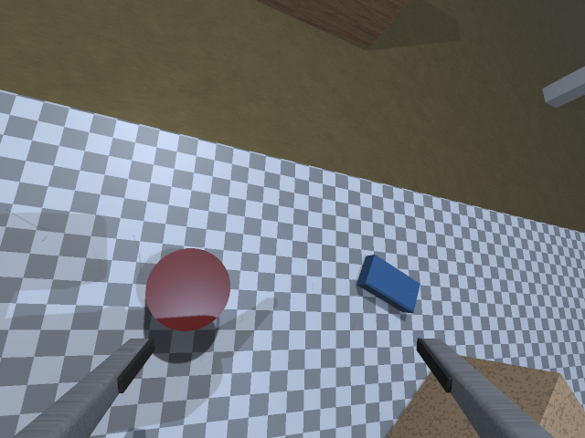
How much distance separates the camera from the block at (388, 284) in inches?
Its depth is about 8.9 inches.
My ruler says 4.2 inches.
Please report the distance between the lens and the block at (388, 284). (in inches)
Based on your figure, 4.2 inches.
